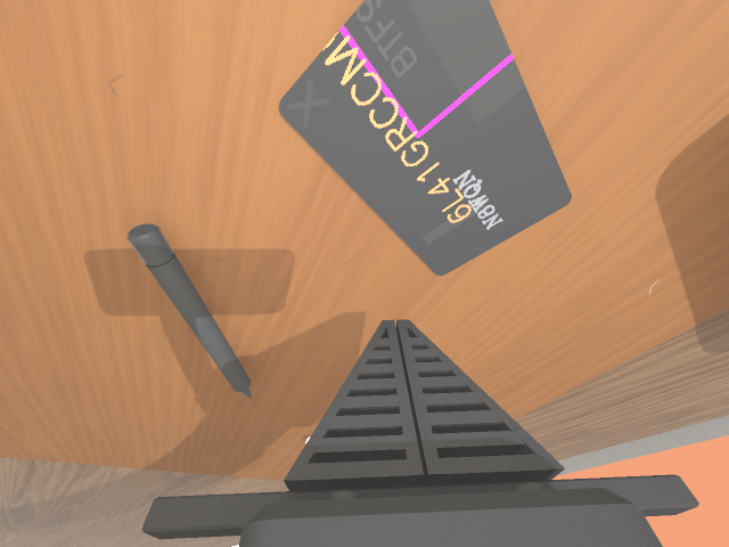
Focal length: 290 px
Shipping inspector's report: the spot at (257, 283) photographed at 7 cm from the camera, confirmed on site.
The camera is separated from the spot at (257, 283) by 7 cm.
